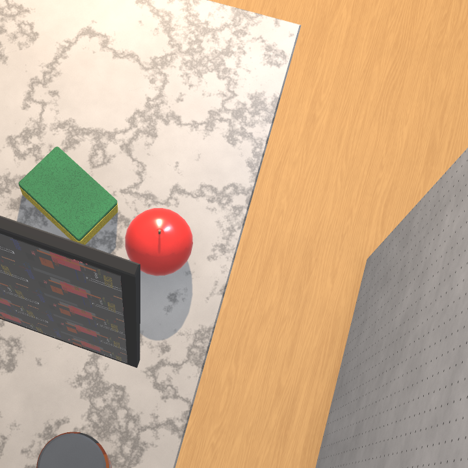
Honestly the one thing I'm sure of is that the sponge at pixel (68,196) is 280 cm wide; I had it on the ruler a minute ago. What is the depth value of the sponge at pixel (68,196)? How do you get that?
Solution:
280 cm can't be right, so I'll go by the picture.
Real size: about 6.4 cm
Opposite edges: (48, 218), (88, 175)
Apparent size = sqrt((88 - 48)^2 + (218 - 175)^2) = 59 px
Focal length: about 970 px
Distance = focal length * real size / apparent size = 970 * 6.4 / 59 = 105.2 cm
